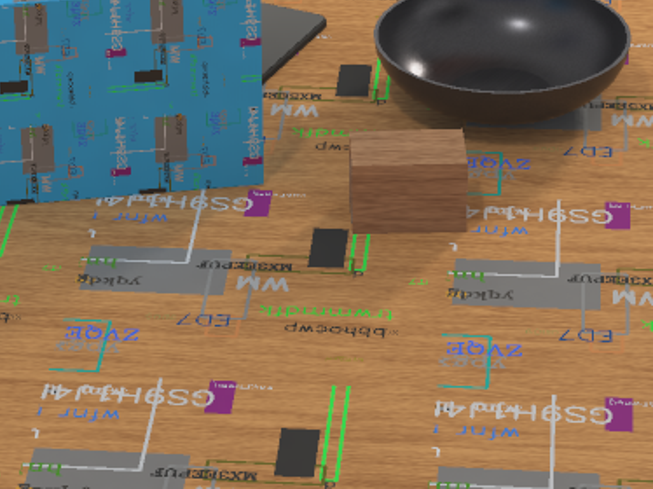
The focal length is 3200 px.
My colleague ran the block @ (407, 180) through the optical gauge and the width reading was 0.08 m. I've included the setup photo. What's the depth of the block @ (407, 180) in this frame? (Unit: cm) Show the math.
Real size = 8.0 cm (your figure)
Endpoints: (350, 181), (467, 181)
Size in pixels = 467 - 350 = 117 px
Depth = focal length * real size / size in pixels = 3200 * 8.0 / 117 = 218.8 cm
